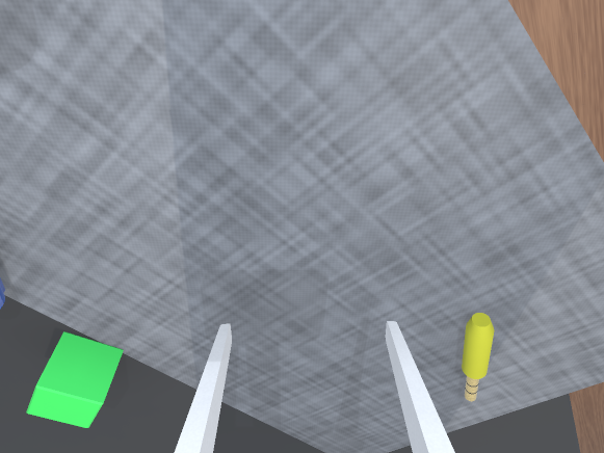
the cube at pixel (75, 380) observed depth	21.4 cm
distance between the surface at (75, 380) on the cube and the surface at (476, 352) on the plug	19.5 cm
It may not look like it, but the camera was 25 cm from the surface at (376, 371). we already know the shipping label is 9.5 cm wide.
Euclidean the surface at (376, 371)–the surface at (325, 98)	16.8 cm
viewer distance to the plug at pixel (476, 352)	21.4 cm
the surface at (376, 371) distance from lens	25 cm
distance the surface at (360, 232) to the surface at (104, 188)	10.3 cm
